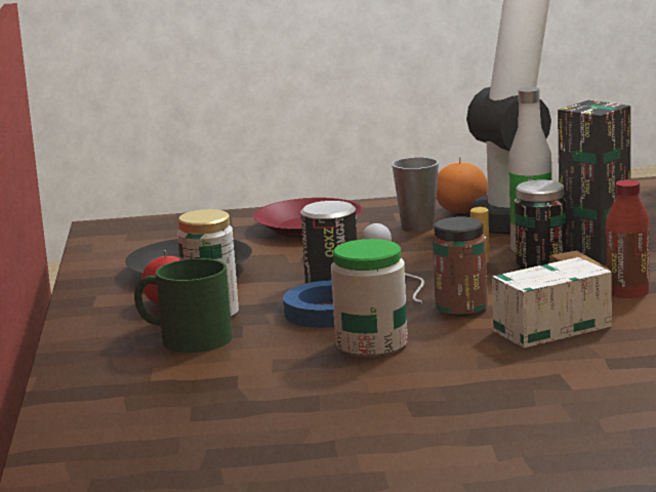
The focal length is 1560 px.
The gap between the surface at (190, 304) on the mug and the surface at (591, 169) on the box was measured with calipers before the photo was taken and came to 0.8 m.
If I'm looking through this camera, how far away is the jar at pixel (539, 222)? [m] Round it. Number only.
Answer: 2.9
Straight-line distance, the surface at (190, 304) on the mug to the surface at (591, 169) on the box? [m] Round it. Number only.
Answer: 0.8
